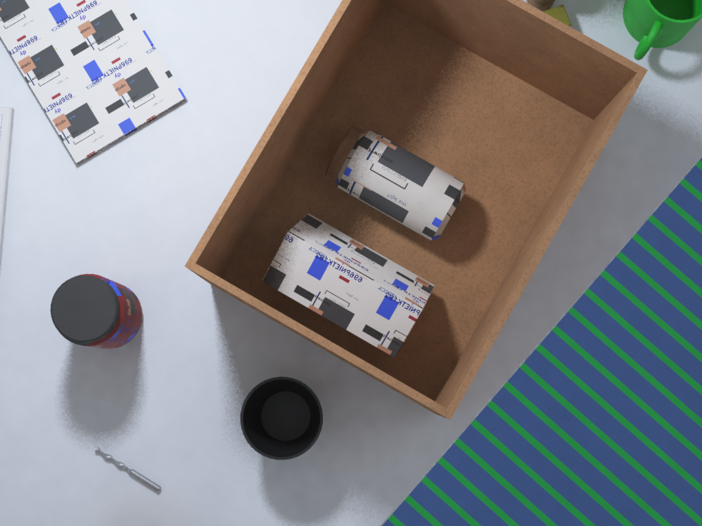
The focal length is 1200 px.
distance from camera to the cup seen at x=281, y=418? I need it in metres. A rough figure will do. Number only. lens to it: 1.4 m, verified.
1.4
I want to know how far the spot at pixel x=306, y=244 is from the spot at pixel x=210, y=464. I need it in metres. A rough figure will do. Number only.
0.3
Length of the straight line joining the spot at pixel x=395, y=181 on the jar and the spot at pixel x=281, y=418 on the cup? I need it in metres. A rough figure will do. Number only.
0.3
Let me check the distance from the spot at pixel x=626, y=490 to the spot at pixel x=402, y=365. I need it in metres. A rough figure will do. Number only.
0.9
